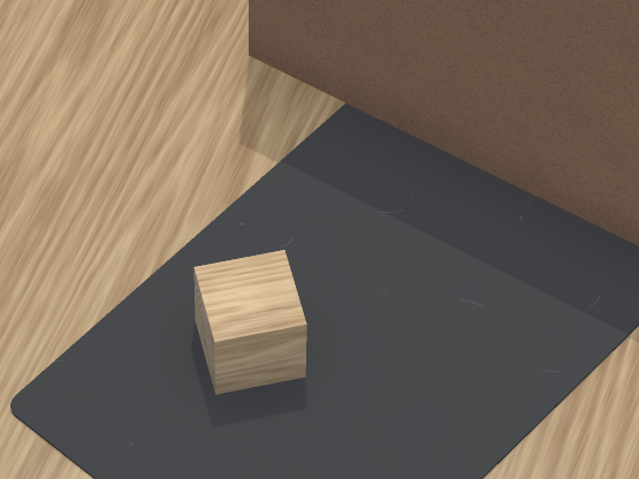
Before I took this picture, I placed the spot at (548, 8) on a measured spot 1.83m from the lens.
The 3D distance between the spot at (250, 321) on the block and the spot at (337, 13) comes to 0.2m.
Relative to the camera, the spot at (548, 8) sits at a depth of 1.83m.
